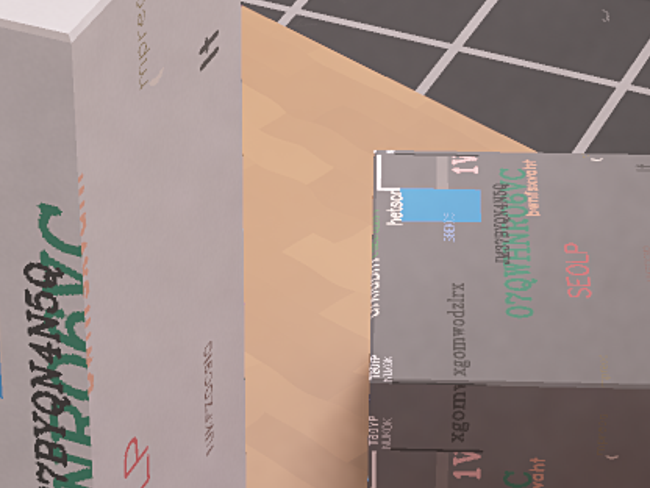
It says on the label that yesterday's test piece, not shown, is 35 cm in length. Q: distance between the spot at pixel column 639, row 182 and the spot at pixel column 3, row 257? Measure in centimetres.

37.2

